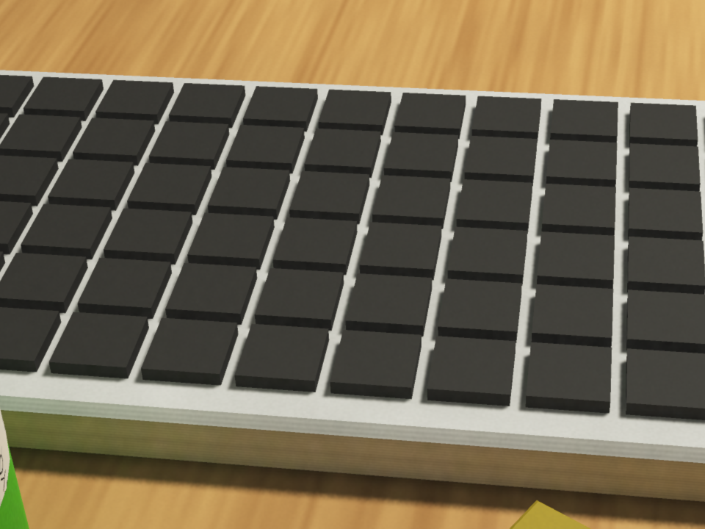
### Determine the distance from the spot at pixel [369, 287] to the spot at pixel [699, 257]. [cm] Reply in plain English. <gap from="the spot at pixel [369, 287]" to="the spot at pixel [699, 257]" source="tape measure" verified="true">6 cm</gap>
The stated value is 6 centimetres.

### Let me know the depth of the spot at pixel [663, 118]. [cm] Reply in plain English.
The camera is 30.5 centimetres from the spot at pixel [663, 118].

